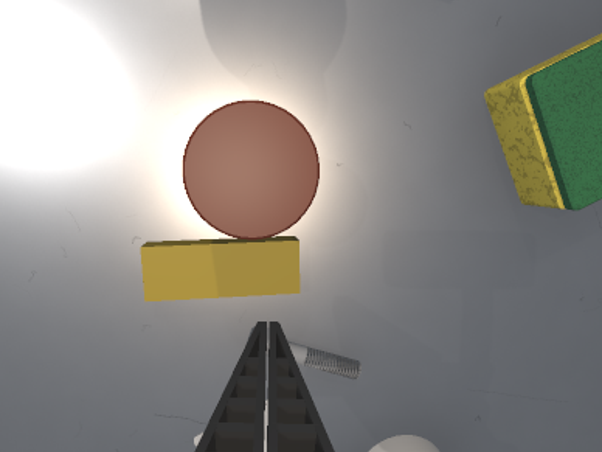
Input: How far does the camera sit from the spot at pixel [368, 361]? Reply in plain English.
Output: About 21.1 cm.
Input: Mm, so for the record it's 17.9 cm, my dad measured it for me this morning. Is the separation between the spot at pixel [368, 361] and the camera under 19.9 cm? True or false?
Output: True
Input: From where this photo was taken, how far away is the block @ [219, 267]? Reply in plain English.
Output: That's 15 cm.
